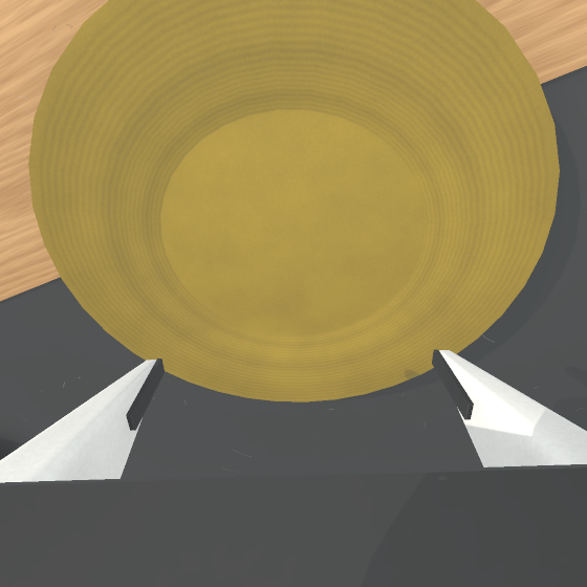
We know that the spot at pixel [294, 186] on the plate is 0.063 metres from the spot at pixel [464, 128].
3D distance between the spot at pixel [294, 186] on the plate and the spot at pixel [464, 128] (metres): 0.063
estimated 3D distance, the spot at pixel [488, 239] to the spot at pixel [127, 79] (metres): 0.144
